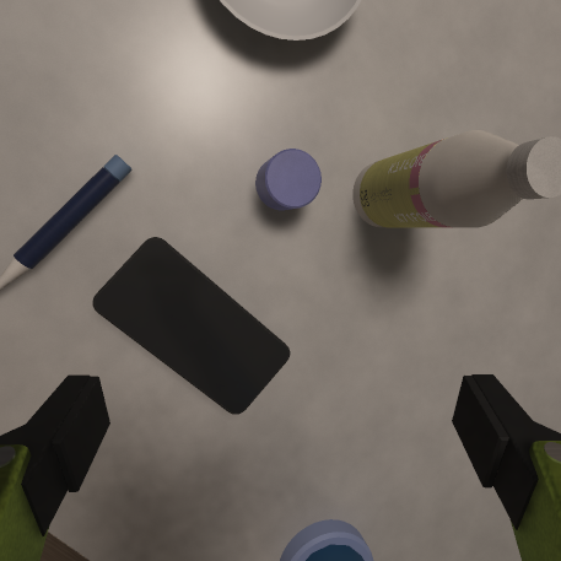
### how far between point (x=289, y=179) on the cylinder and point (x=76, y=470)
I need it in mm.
255 millimetres

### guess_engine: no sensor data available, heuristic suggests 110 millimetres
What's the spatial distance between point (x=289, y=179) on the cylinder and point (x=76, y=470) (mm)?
255 millimetres

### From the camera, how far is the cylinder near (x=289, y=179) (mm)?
314 millimetres

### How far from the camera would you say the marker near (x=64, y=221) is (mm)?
307 millimetres

